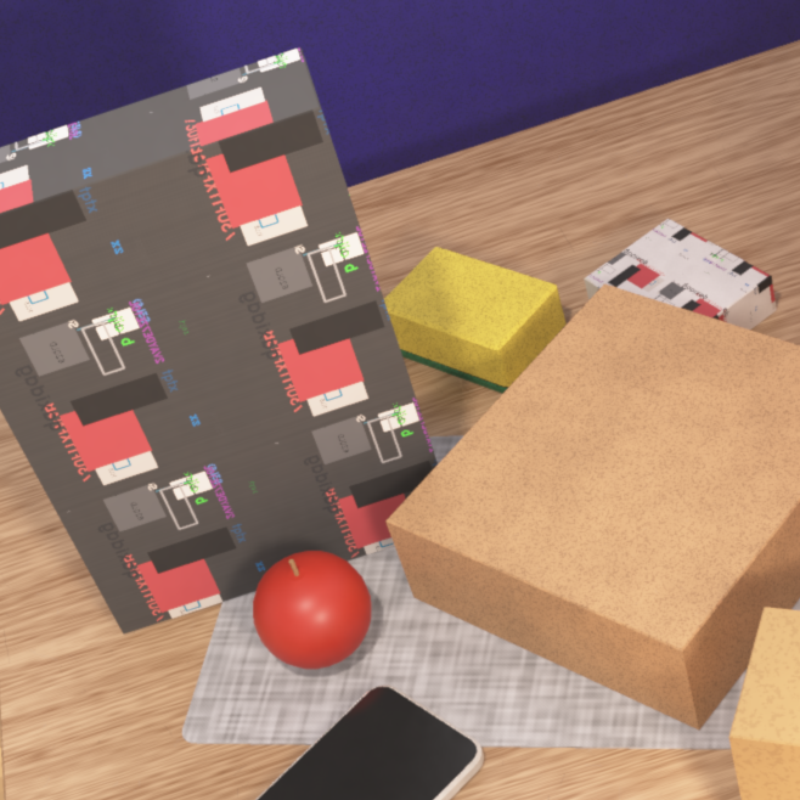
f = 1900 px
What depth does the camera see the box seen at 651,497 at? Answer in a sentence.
Relative to the camera, the box seen at 651,497 sits at a depth of 0.928 metres.
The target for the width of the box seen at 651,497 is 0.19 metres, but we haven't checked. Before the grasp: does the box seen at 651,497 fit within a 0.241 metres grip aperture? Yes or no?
yes
